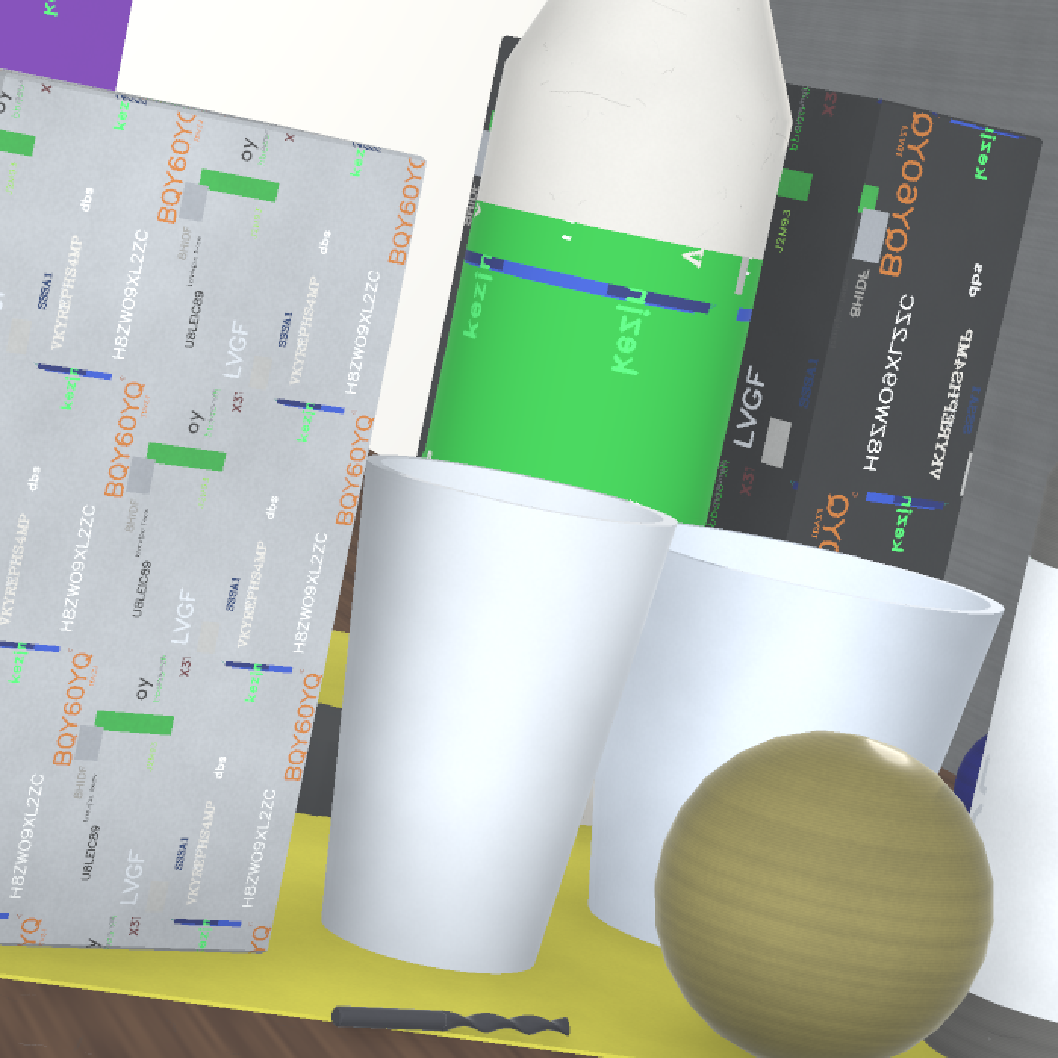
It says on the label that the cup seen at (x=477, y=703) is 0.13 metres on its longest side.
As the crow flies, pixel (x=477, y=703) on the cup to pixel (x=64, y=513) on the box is 0.117 metres.
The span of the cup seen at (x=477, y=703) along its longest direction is 0.13 metres.
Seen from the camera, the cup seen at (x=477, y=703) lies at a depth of 0.796 metres.
